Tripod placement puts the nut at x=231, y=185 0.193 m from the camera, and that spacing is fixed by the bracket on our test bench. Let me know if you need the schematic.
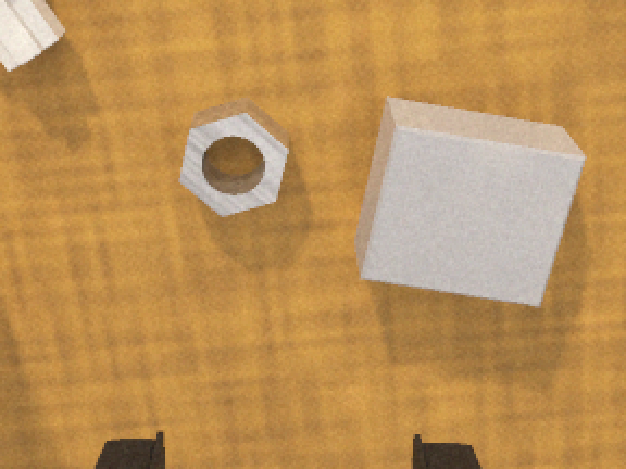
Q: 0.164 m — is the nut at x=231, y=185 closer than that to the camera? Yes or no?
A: no
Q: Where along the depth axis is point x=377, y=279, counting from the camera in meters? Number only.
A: 0.189
